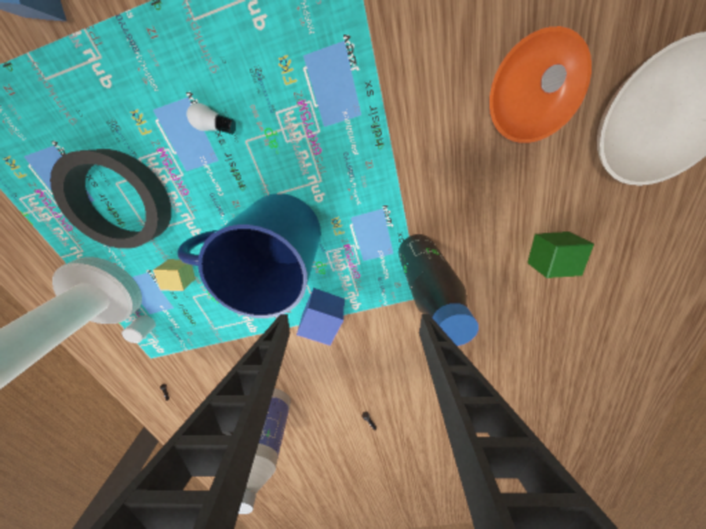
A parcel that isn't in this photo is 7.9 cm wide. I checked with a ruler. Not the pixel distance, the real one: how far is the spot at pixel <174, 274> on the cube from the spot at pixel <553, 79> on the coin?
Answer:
42.3 cm
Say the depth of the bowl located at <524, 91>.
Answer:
23.7 cm
